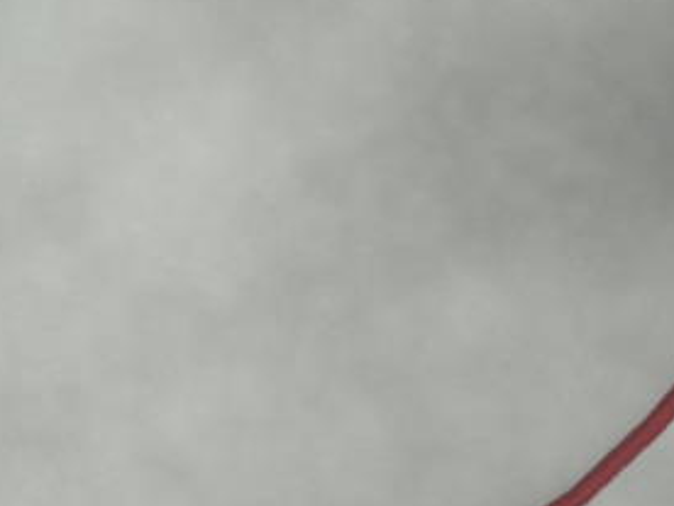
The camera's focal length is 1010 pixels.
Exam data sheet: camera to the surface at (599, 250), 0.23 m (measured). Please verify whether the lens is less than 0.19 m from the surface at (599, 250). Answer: Nope
